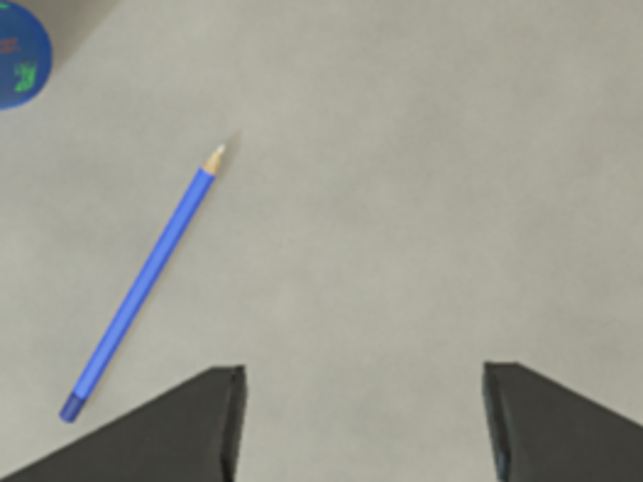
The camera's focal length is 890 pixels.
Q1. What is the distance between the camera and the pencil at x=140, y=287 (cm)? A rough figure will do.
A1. Its depth is about 36 cm.

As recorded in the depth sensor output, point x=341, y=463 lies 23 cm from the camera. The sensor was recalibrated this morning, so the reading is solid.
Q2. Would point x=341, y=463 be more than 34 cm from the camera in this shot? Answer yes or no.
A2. No

